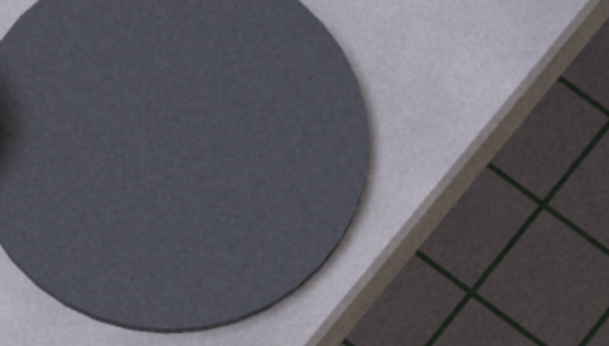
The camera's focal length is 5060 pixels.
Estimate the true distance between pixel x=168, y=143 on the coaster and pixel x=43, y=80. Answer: Somewhere around 0.04 m.
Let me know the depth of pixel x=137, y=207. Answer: That's 1.26 m.
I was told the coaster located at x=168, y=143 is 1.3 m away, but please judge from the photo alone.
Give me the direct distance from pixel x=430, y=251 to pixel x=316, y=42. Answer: That's roughly 0.9 m.
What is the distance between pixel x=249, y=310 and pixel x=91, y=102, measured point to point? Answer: Somewhere around 0.07 m.
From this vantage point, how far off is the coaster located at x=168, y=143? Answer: It's about 1.26 m away.
